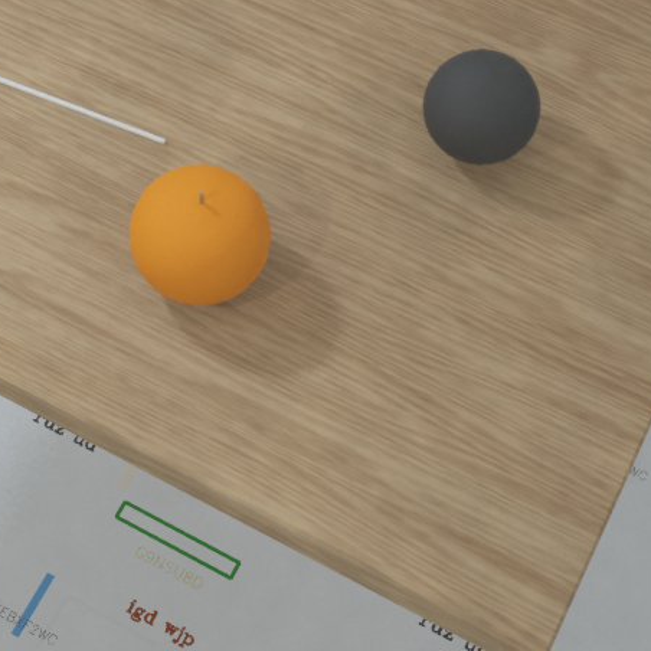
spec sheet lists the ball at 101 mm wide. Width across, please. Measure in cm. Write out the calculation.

Actual size ≈ 10.1 cm, as given
Answer: 10.1 cm
